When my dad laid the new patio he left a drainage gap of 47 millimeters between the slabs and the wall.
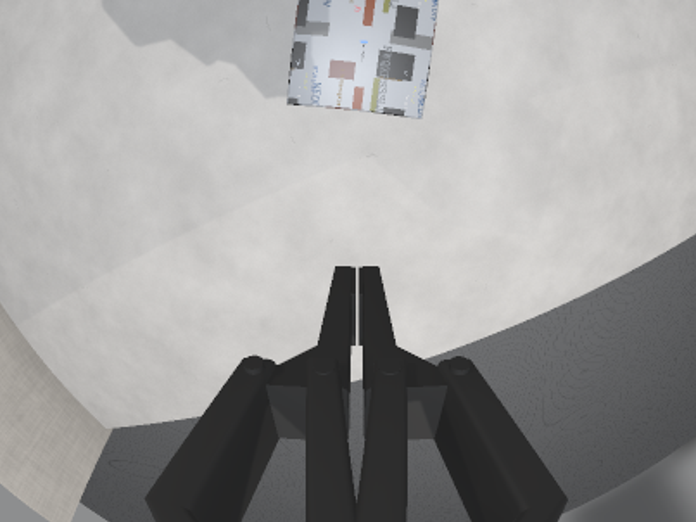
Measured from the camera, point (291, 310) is 296 millimeters away.
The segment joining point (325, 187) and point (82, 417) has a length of 477 millimeters.
